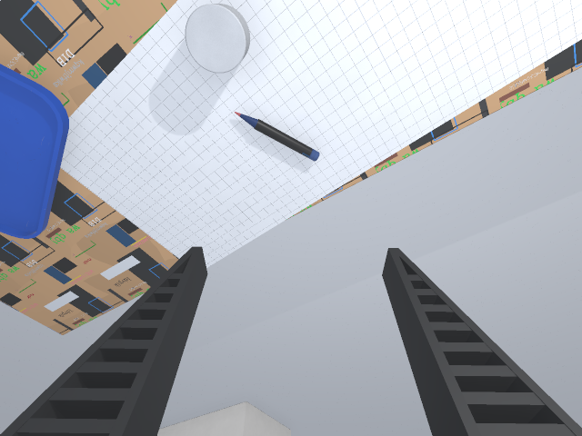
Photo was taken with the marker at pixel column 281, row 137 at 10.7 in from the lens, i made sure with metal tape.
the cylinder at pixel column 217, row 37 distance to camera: 8.2 in
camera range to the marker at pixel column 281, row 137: 10.7 in
